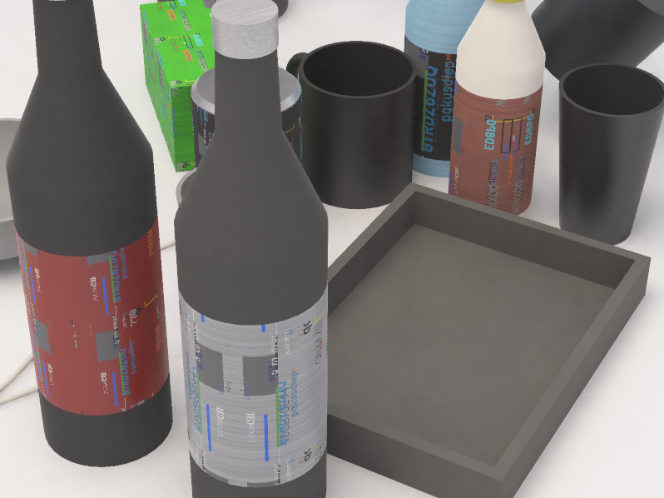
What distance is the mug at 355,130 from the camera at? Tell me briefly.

Approximately 103.3 cm.

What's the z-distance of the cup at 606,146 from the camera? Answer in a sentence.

It's roughly 97.8 cm from the lens.

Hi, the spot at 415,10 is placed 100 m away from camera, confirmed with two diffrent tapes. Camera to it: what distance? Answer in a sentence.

Roughly 104.8 cm. The 100 m figure must have the wrong number or unit.

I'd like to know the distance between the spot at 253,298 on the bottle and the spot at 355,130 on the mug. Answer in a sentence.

It's about 34 cm.

